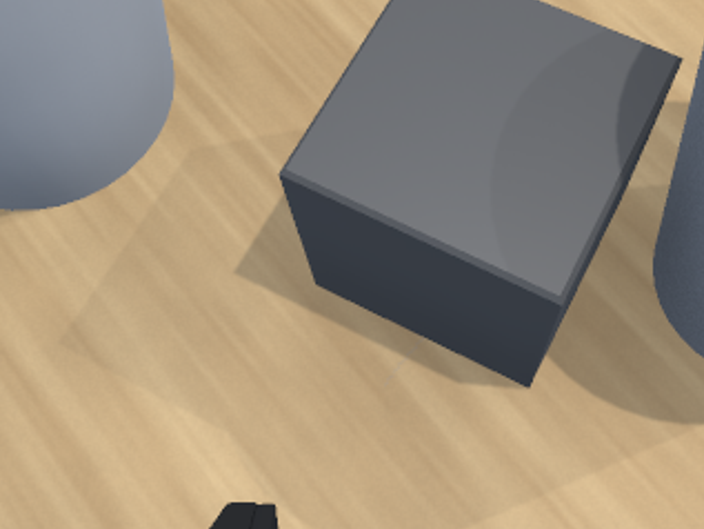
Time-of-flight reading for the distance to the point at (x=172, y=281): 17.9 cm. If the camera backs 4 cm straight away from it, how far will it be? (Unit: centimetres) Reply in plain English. That comes to 21.9 cm.
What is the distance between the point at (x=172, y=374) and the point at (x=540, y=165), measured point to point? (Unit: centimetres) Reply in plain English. The Euclidean distance from the point at (x=172, y=374) to the point at (x=540, y=165) measures 8.3 cm.
